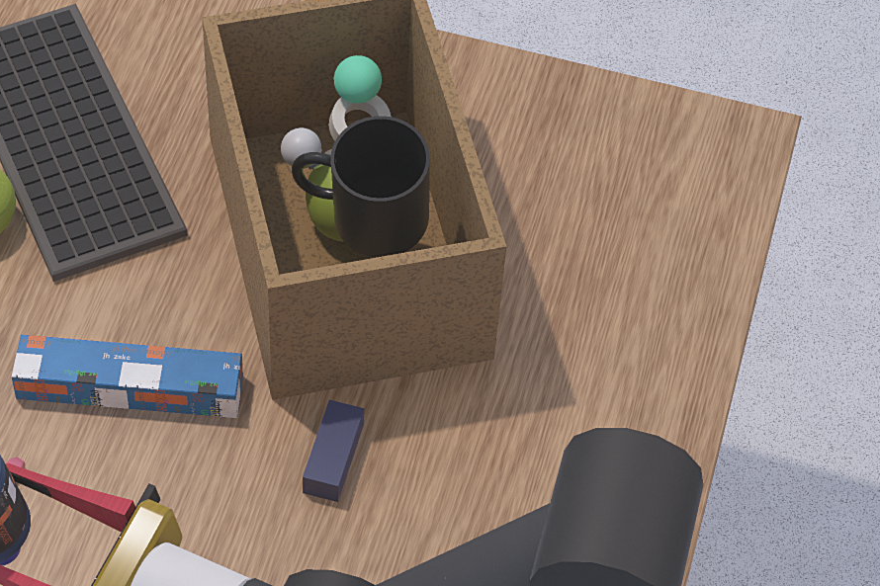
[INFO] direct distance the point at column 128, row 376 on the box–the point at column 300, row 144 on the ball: 0.25 meters.
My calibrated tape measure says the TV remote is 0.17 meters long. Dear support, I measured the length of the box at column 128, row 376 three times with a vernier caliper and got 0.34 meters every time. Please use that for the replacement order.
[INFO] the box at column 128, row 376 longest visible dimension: 0.34 meters.
